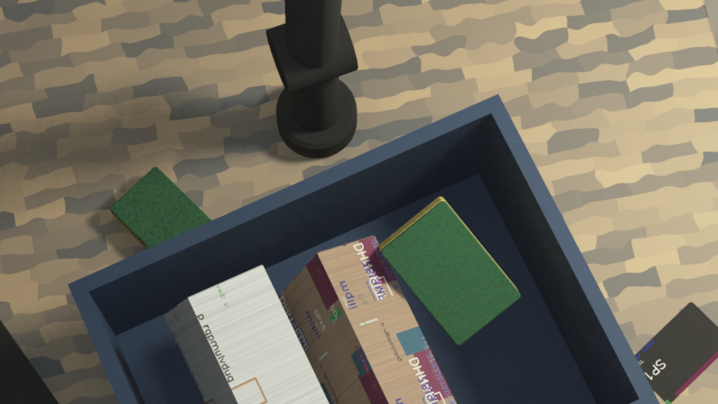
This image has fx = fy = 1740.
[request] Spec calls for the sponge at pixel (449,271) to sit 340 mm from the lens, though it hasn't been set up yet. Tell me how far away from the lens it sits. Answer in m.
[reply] About 1.46 m
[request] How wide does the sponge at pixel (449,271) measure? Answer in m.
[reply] About 0.07 m
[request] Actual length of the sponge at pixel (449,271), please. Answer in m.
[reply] About 0.11 m
